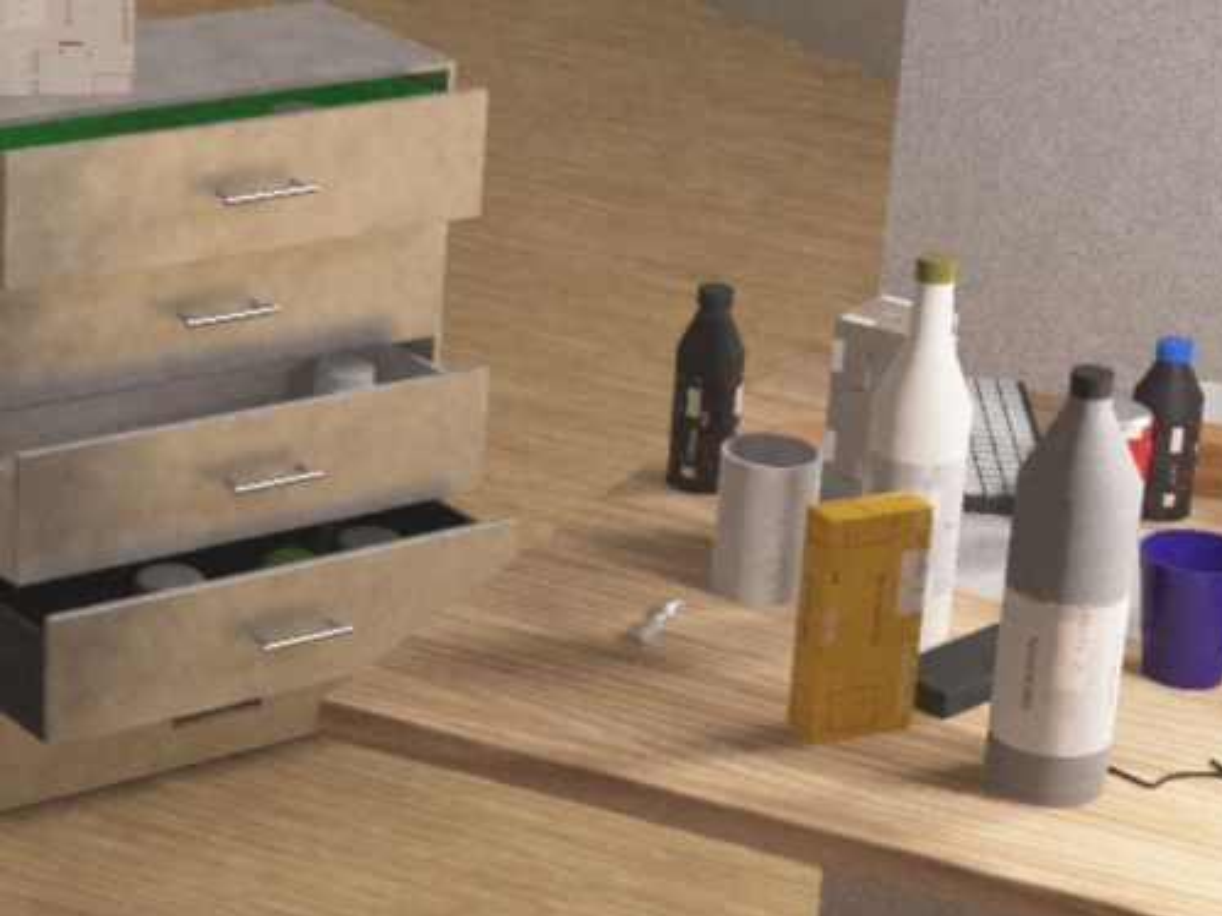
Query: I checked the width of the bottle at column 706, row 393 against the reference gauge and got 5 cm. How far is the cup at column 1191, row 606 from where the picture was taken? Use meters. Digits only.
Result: 2.7
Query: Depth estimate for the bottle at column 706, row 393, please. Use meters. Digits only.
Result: 2.96
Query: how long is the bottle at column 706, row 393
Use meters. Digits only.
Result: 0.16
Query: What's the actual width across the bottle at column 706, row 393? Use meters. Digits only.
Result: 0.05
